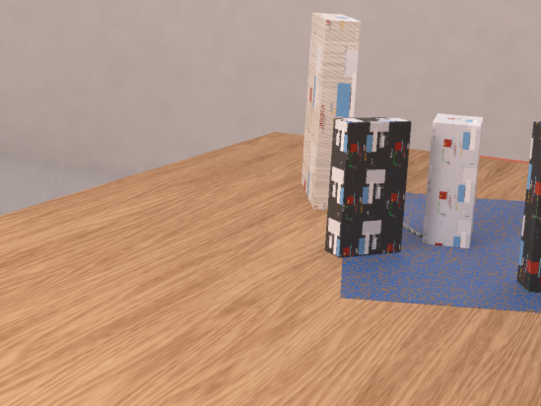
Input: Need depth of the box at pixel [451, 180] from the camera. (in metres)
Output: About 1.45 m.
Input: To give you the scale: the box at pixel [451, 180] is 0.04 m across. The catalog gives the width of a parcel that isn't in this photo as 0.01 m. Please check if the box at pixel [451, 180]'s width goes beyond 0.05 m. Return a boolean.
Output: False
